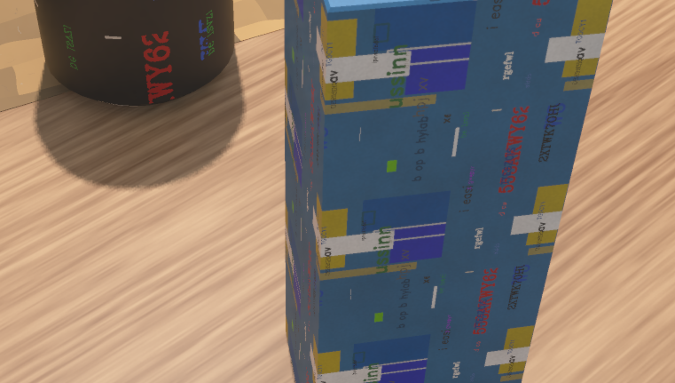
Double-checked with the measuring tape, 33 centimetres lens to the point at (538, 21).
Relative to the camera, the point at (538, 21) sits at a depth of 33 centimetres.
